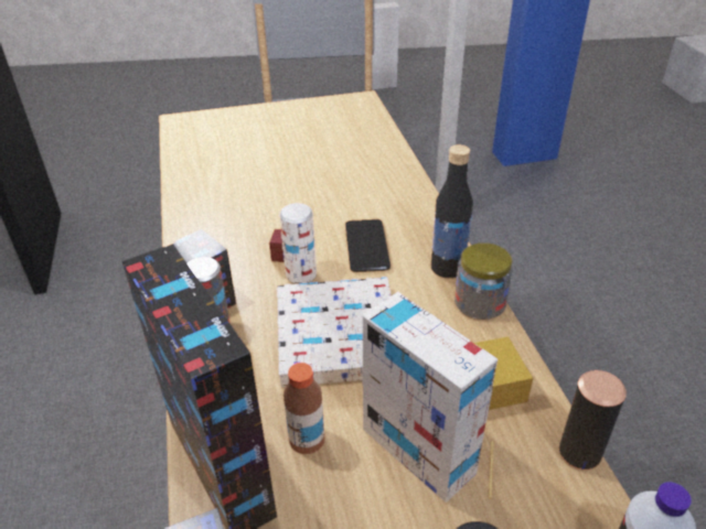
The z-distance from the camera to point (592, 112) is 3377 mm.
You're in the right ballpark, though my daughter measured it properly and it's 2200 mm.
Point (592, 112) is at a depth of 2200 mm.
